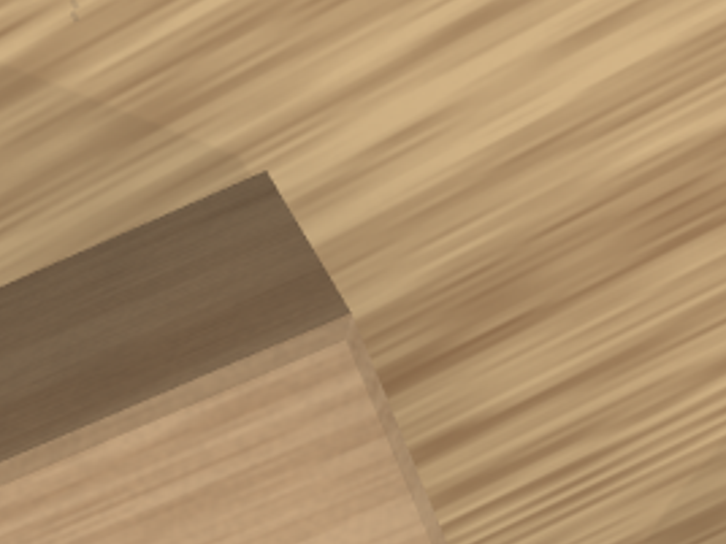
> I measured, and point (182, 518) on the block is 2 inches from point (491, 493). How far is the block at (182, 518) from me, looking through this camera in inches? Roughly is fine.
4 inches
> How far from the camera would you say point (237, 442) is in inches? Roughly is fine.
4 inches
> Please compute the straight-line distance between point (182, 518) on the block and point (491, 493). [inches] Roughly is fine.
2 inches
